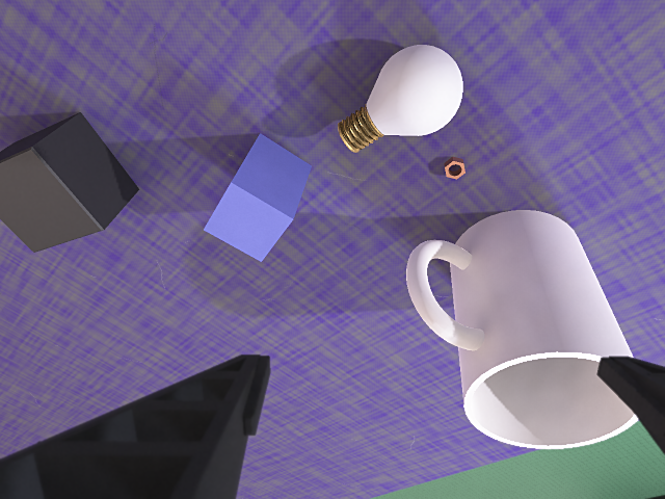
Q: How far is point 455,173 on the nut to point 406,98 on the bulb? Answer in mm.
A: ~69 millimeters
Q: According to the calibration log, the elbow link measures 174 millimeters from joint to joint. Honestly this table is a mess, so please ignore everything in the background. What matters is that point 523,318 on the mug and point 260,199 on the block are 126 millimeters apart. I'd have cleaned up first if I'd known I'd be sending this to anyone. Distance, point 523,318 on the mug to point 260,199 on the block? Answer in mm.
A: 126 millimeters
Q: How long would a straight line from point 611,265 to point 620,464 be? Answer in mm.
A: ~1613 millimeters
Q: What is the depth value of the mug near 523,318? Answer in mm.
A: ~192 millimeters
